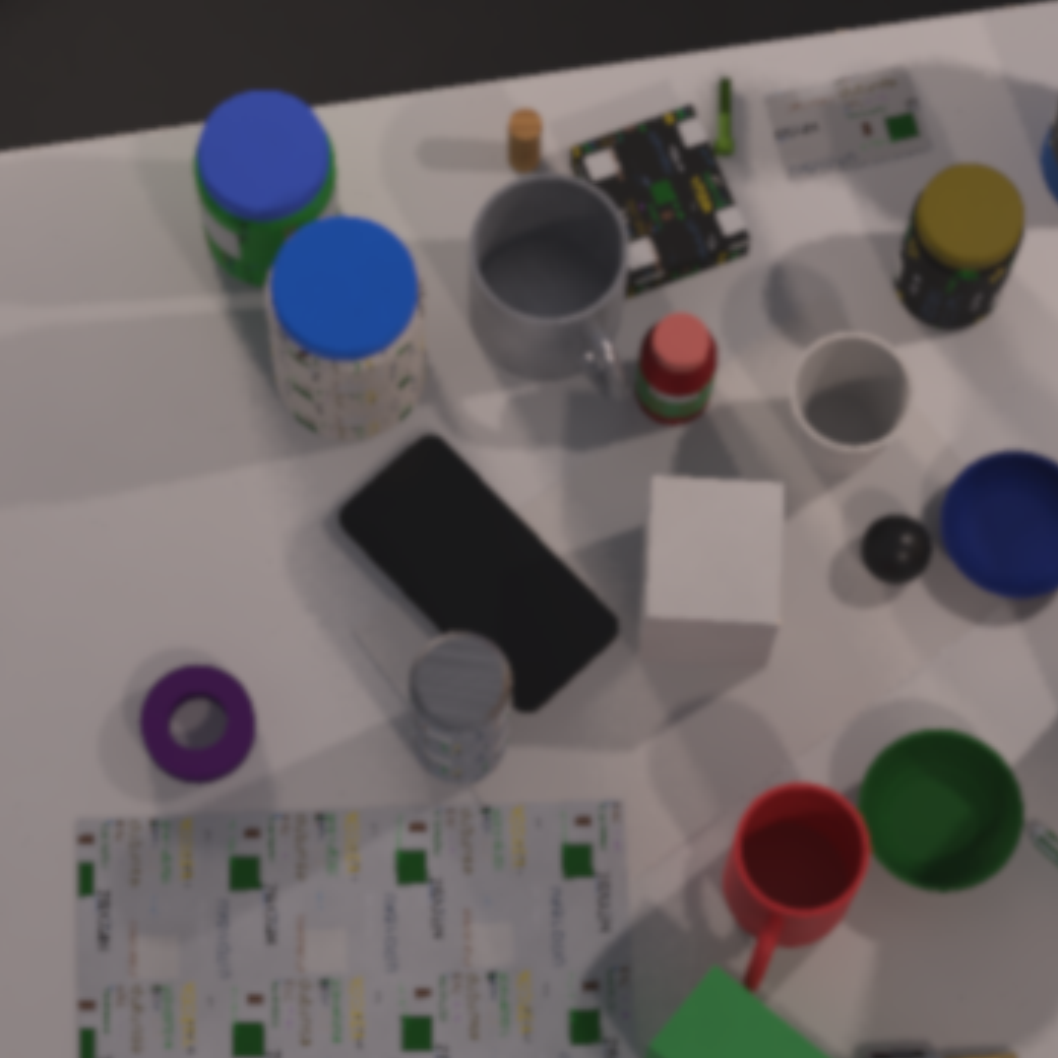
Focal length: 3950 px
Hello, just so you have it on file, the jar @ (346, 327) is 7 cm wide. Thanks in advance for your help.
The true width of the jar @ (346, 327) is 7 cm.
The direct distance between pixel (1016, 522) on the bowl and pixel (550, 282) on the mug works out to 25 cm.
